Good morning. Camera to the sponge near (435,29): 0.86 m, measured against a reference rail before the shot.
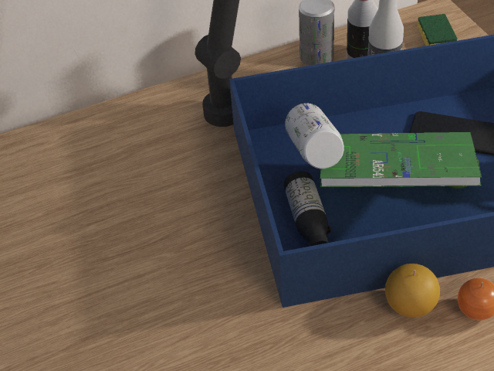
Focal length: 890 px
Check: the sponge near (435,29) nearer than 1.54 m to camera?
yes

